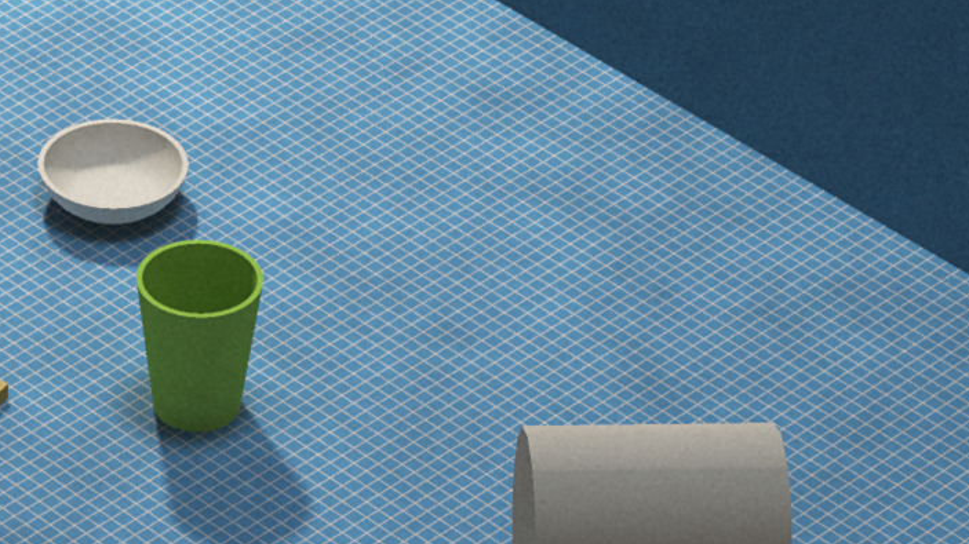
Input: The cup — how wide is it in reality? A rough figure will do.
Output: 6 centimeters
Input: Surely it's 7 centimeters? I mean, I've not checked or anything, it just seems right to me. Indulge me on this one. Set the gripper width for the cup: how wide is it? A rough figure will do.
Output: 6 centimeters
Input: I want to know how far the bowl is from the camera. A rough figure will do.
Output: 310 centimeters
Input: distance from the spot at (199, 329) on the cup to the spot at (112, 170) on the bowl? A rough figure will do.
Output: 24 centimeters
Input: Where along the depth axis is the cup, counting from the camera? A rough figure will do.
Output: 288 centimeters
